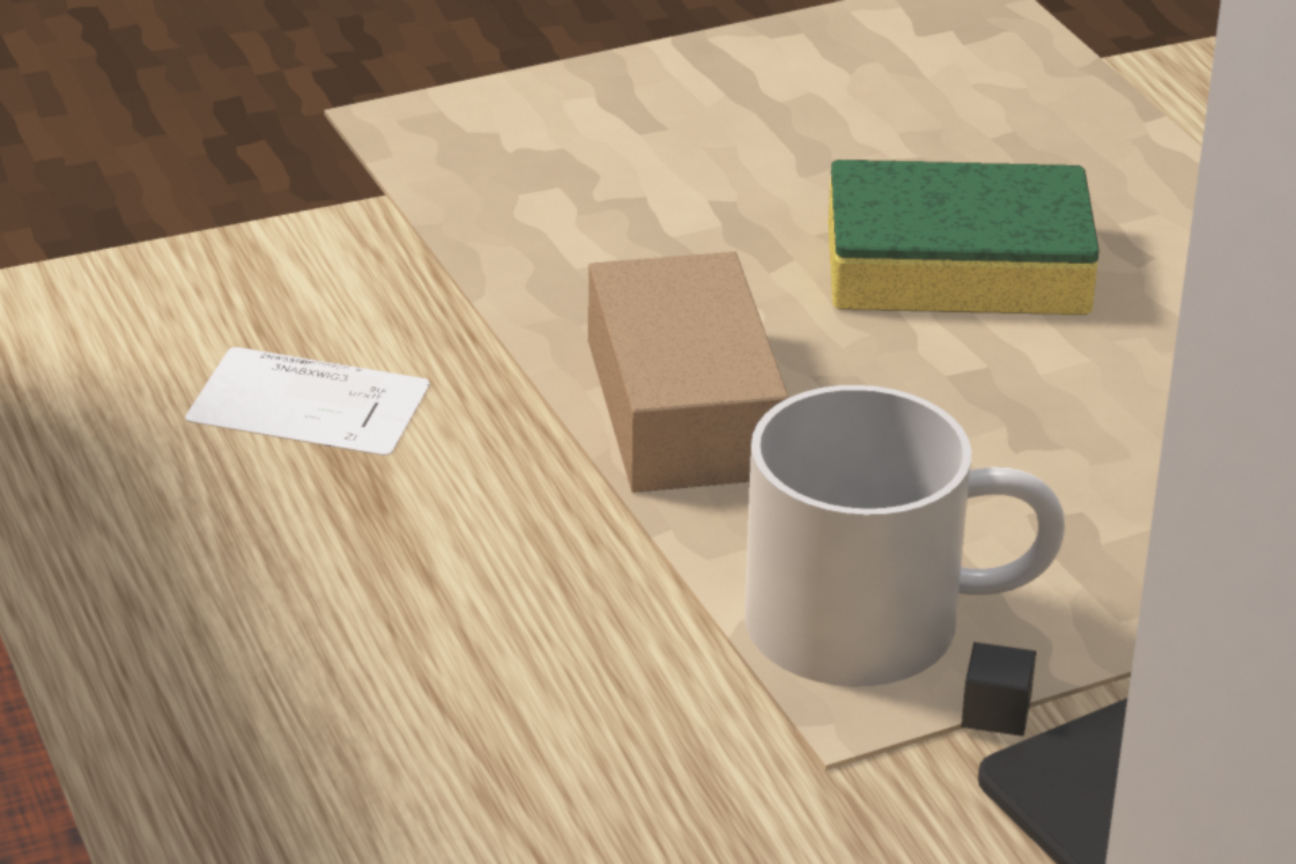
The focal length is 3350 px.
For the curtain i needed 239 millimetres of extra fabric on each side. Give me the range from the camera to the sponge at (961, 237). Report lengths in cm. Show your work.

Real size ≈ 11.2 cm
Endpoints: (829, 234), (1097, 240)
Size in the image = √((1097 - 829)² + (240 - 234)²) = 268 px
Distance from the camera = focal length × real size / size in the image = 3350 × 11.2 / 268 = 140.0 cm
